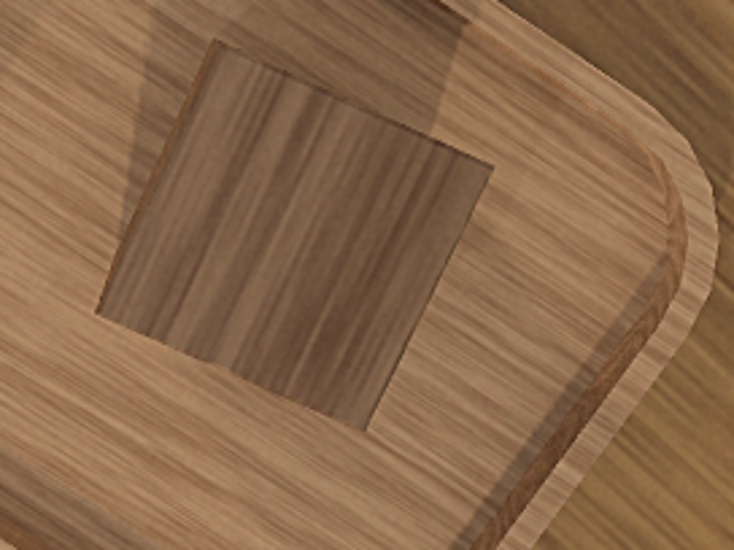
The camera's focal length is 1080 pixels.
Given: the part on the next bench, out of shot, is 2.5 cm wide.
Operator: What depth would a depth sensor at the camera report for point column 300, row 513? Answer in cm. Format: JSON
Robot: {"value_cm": 29.5}
